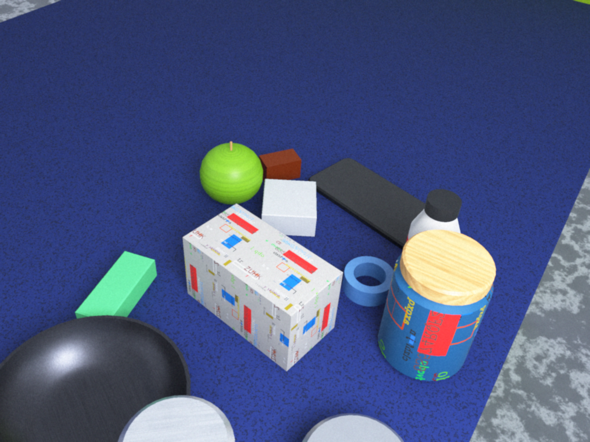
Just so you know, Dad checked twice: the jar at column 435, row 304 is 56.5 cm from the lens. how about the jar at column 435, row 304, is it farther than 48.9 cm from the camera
Yes.
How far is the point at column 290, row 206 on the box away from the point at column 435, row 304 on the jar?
28.9 cm.
